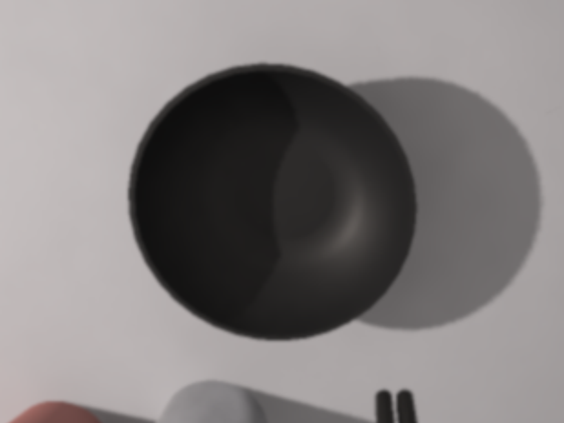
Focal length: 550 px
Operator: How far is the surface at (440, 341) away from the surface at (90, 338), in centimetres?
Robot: 21.4
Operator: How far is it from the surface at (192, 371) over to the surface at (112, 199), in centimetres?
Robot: 11.6
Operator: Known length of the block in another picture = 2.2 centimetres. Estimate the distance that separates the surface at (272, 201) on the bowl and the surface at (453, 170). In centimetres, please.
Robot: 10.3
